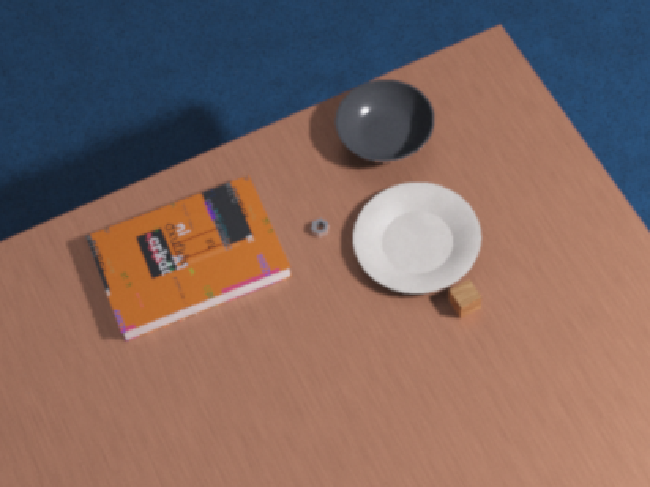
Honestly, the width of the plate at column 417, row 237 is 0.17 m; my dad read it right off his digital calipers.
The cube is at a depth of 1.87 m.
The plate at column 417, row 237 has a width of 0.17 m.
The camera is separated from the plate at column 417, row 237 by 1.95 m.
